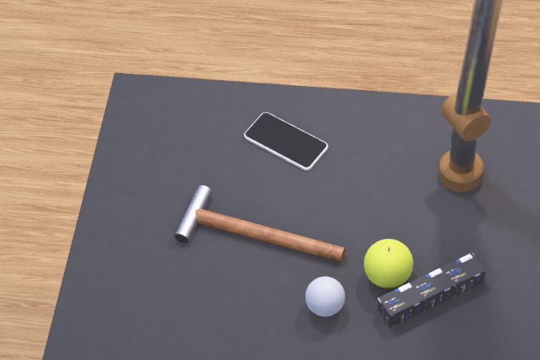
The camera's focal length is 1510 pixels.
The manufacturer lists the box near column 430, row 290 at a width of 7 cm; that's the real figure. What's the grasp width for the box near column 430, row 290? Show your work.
Real size ≈ 7.0 cm (from the question)
There's nothing to calculate: the width is 7.0 cm.
